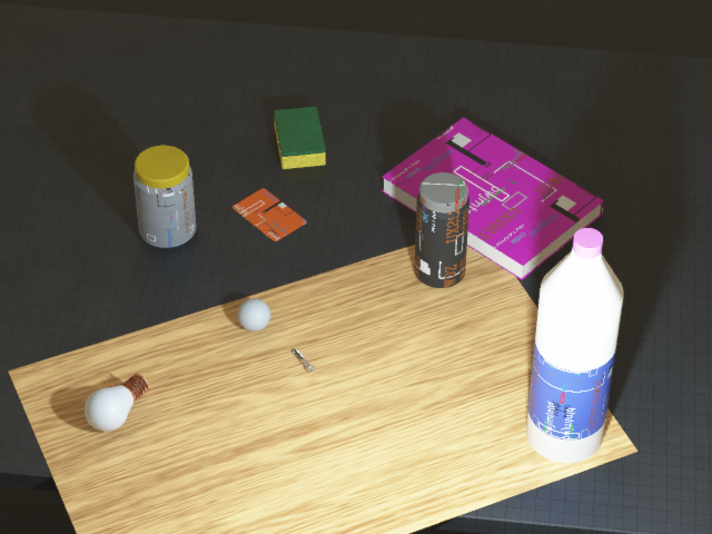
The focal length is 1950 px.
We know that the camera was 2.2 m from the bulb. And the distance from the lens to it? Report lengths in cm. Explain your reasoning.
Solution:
Distance from the camera ≈ 220.0 cm, as given
Answer: 220.0 cm
